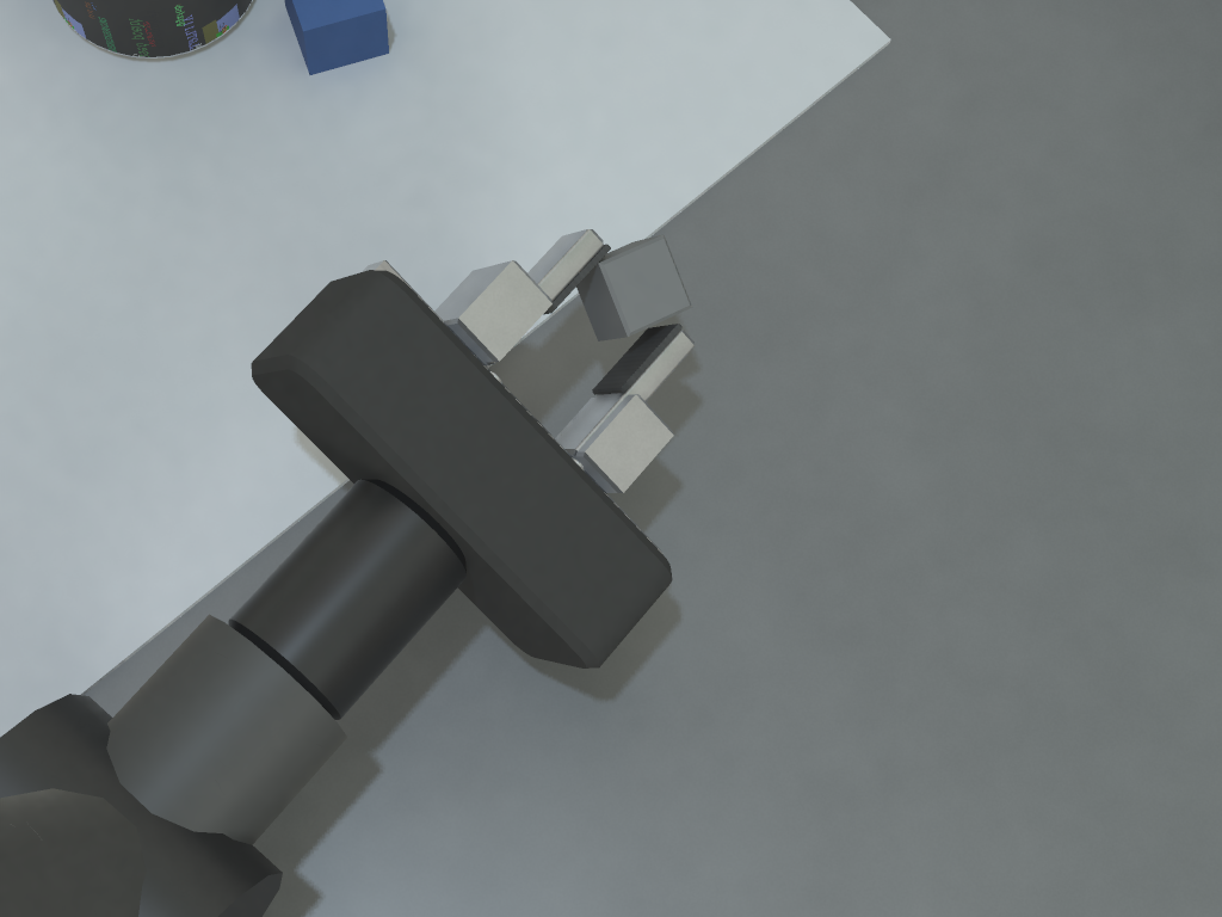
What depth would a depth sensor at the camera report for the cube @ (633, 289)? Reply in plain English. The cube @ (633, 289) has a depth from the camera of 22.7 inches.
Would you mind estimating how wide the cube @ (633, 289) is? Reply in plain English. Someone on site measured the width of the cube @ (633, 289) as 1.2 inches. The physical width of the cube @ (633, 289) comes out to 1.2 inches.
